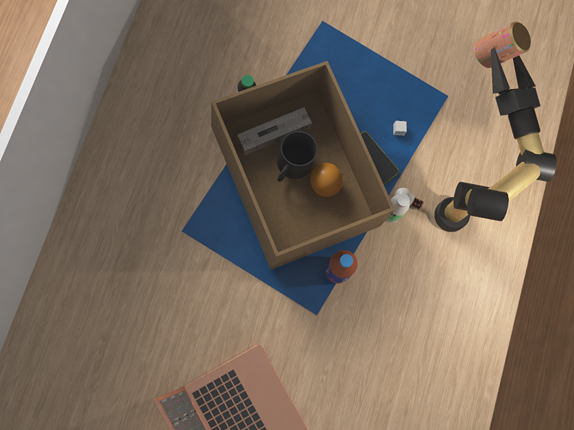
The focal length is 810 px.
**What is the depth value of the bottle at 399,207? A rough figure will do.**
1.9 m

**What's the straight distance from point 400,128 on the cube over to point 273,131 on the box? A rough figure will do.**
0.3 m

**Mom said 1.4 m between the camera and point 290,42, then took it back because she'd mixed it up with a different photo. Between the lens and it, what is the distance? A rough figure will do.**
2.1 m

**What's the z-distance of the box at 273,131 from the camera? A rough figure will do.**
2 m

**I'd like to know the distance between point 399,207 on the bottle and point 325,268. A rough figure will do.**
0.2 m

